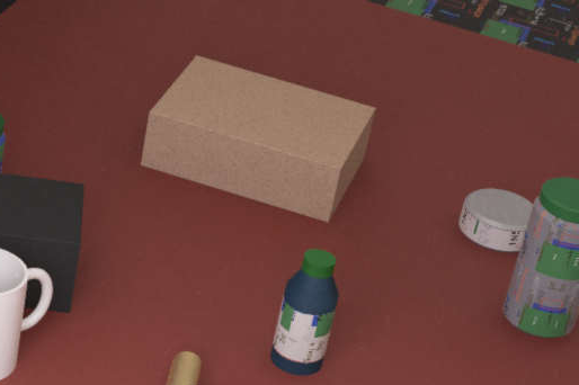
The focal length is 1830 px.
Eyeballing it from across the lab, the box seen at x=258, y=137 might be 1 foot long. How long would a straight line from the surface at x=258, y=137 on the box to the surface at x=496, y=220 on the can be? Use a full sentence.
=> In the real scene, the surface at x=258, y=137 on the box and the surface at x=496, y=220 on the can are separated by 0.9 feet, point to point.
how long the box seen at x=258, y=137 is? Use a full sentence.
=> The span of the box seen at x=258, y=137 along its longest direction is 0.8 feet.
